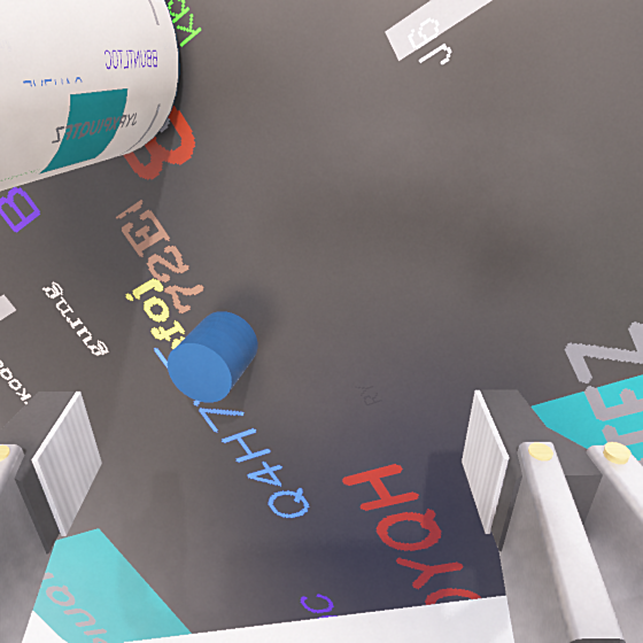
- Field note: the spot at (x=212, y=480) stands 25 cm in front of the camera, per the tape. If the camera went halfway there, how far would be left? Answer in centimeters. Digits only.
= 12.5
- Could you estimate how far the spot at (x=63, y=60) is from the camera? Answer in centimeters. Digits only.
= 11.4
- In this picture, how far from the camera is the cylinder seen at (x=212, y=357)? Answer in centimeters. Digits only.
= 18.1
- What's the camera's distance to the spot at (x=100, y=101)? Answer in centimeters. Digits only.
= 13
